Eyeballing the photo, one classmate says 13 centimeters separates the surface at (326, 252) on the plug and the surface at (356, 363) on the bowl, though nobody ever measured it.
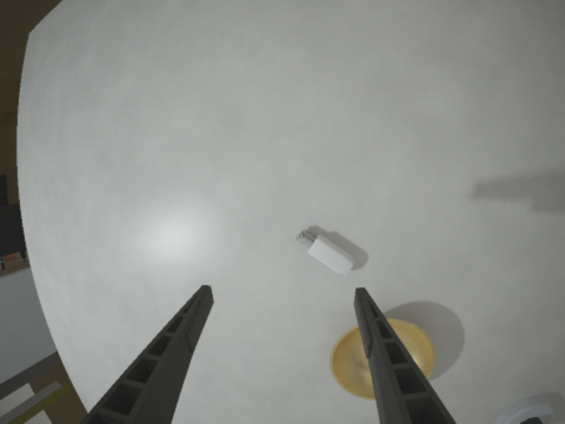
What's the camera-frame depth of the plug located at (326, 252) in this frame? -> 24.9 centimeters
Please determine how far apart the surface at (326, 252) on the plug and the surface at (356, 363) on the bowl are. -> 12.8 centimeters
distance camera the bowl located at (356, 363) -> 26.4 centimeters
